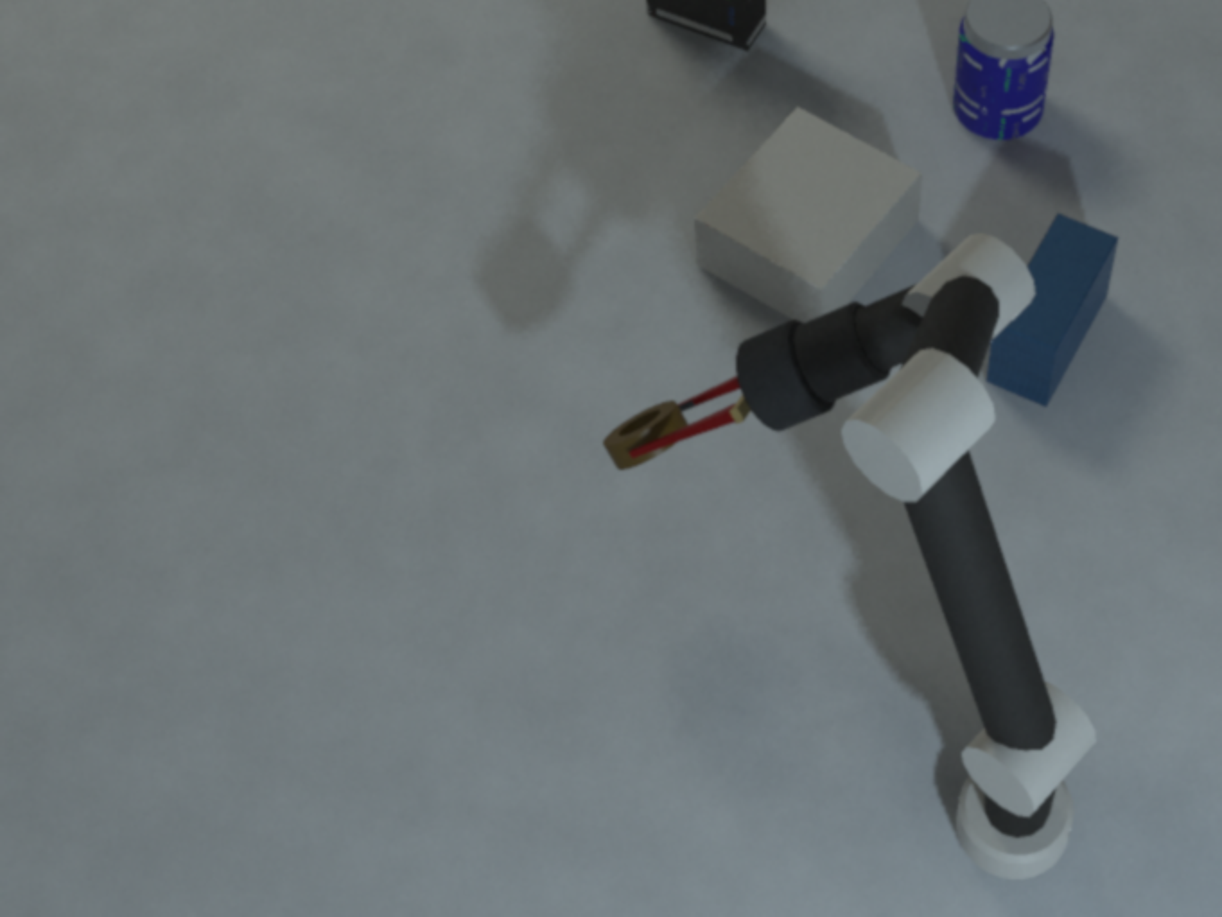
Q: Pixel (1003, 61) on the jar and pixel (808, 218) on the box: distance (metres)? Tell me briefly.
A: 0.2 m or so.
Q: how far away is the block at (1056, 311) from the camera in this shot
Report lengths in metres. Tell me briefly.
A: Looks like 1.61 m.
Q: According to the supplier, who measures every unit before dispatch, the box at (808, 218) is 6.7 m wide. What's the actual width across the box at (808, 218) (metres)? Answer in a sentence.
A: About 0.13 m, going by the photo. Is 6.7 m a typo?
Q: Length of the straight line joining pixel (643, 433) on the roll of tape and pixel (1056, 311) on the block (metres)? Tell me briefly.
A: Straight line: 0.34 m.
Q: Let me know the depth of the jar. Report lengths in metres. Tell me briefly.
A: About 1.73 m from the camera.
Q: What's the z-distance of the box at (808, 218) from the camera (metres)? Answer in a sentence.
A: That's 1.68 m.
